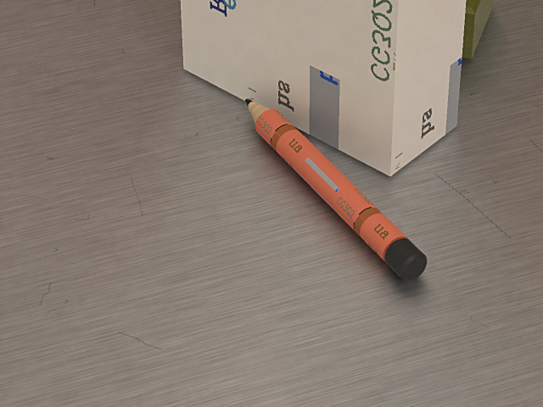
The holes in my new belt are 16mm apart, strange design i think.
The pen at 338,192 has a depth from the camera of 589mm.
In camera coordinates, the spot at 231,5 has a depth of 621mm.
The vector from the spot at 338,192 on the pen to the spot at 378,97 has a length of 34mm.
